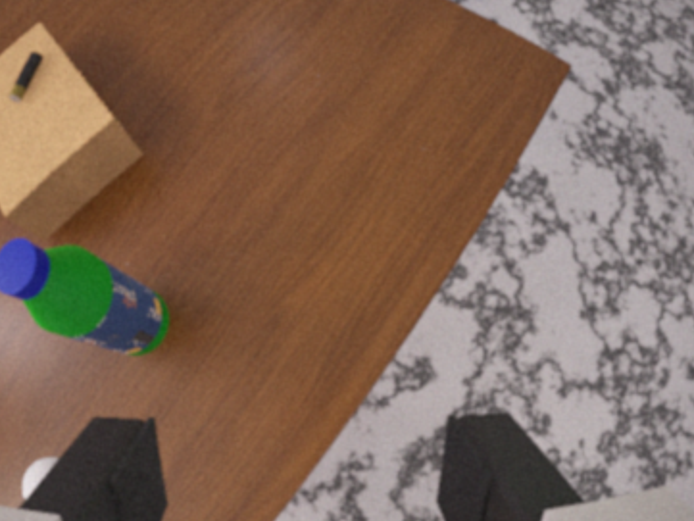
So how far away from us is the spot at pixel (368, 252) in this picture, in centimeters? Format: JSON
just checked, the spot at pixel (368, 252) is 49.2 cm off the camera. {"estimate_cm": 49.2}
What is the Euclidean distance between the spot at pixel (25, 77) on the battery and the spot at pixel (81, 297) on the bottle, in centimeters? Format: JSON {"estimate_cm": 35}
